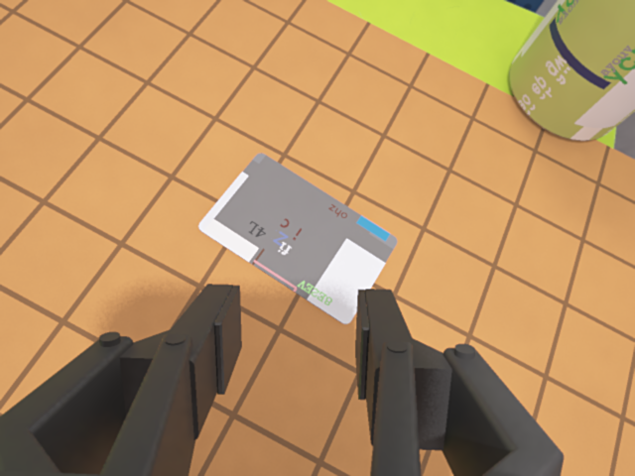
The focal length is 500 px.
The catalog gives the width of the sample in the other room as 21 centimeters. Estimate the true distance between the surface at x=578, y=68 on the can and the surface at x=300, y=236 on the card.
The distance from the surface at x=578, y=68 on the can to the surface at x=300, y=236 on the card is 16.8 centimeters.
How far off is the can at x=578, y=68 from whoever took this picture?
Seen from the camera, the can at x=578, y=68 lies at a depth of 25.8 centimeters.
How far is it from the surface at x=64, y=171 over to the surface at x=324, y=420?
The Euclidean distance from the surface at x=64, y=171 to the surface at x=324, y=420 measures 16.8 centimeters.
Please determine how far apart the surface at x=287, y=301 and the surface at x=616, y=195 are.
The direct distance between the surface at x=287, y=301 and the surface at x=616, y=195 works out to 20.6 centimeters.
